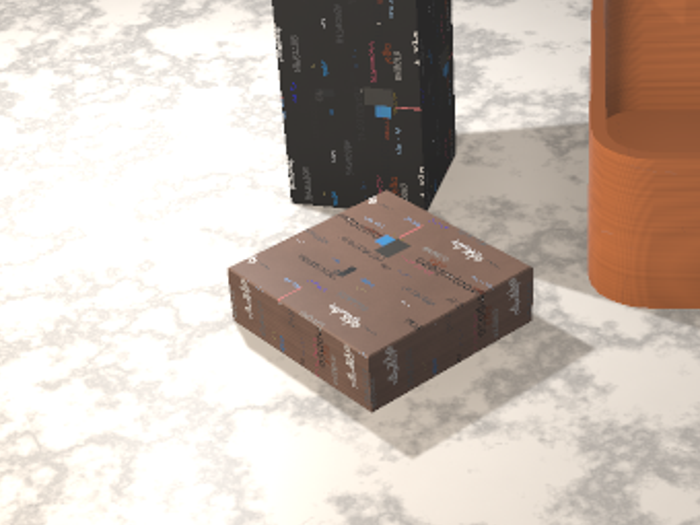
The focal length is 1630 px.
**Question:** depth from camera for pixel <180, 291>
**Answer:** Approximately 815 mm.

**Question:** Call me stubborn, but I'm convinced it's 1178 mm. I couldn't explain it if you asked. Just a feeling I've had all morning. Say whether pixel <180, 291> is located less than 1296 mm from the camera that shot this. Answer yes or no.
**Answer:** Yes.

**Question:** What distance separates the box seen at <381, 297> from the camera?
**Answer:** Approximately 743 mm.

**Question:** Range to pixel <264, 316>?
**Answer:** Approximately 763 mm.

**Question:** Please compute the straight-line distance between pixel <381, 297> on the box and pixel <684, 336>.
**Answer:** Approximately 142 mm.

